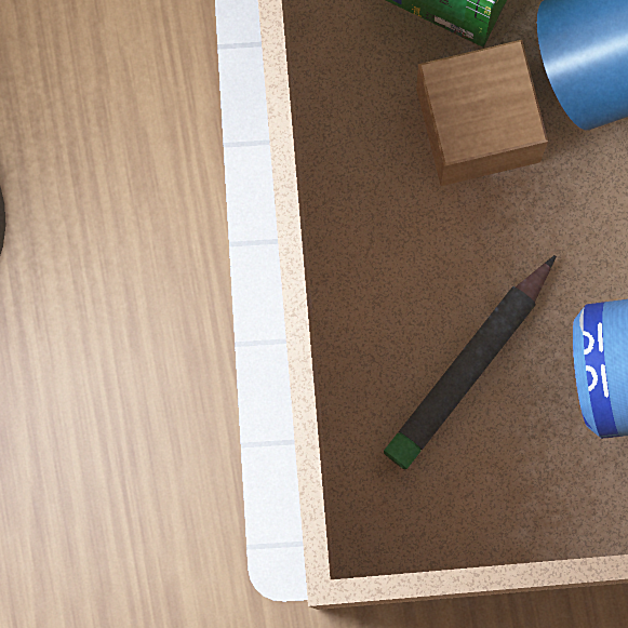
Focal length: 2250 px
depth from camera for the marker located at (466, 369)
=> 1118mm.
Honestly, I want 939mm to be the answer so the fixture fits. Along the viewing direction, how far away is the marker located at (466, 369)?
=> 1118mm.
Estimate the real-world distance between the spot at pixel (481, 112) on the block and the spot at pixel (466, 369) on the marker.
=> 127mm.
